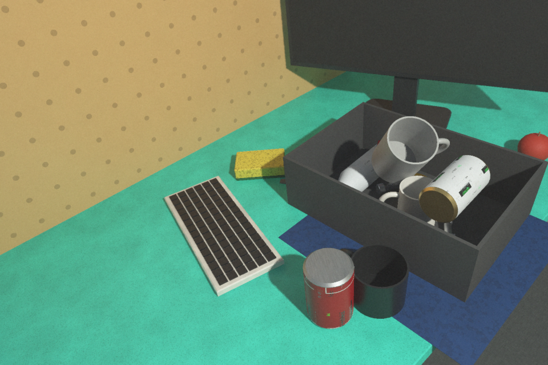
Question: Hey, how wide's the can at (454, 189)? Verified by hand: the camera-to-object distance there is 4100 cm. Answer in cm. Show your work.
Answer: 4100 cm can't be right, so I'll go by the picture.
Depth ≈ 69.5 cm
Edge pixels: (440, 173), (469, 202)
Size in the image = √((469 - 440)² + (202 - 173)²) = 41 px
Focal length ≈ 440 px
Real size = depth · size in the image / focal length = 69.5 · 41 / 440 = 6.5 cm
